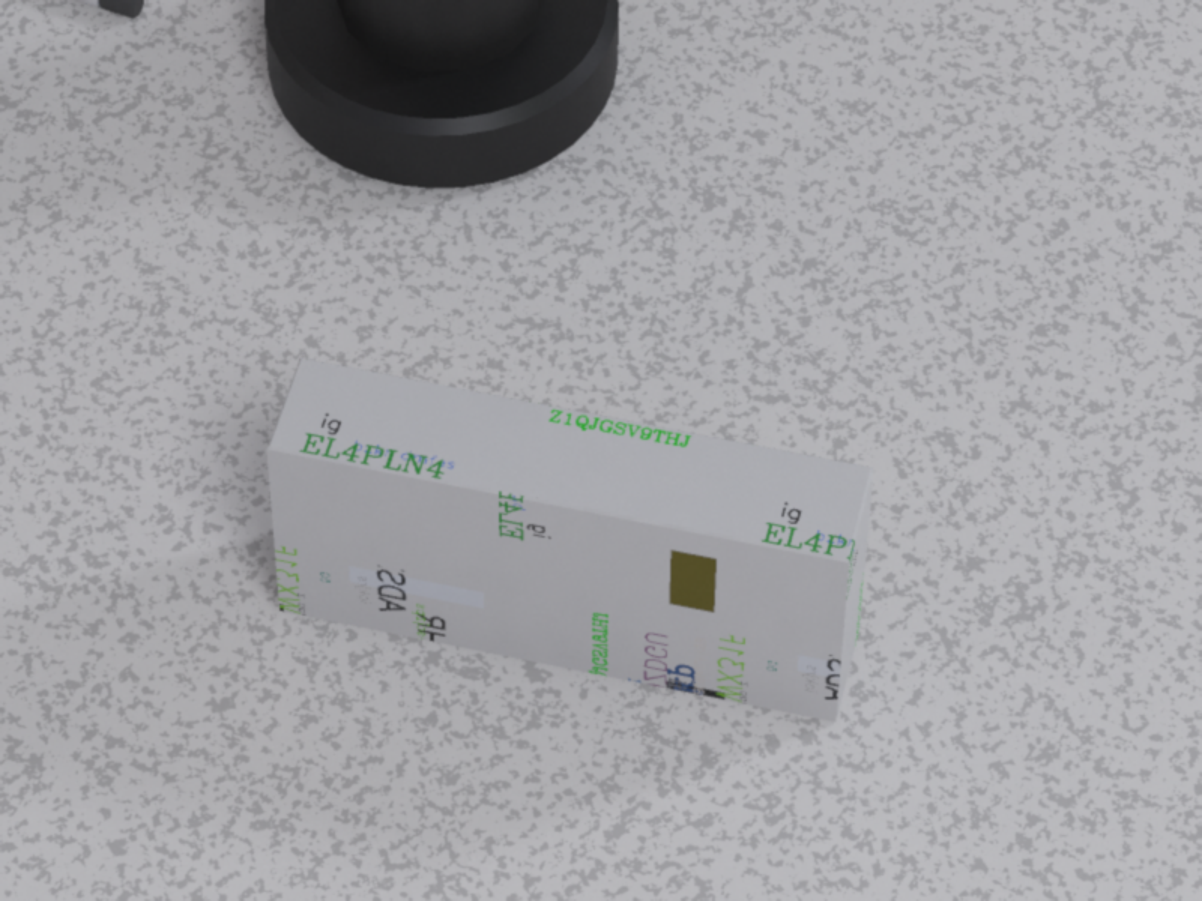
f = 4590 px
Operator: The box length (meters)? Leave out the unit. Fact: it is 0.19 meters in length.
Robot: 0.19
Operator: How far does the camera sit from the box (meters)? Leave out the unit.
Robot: 1.43
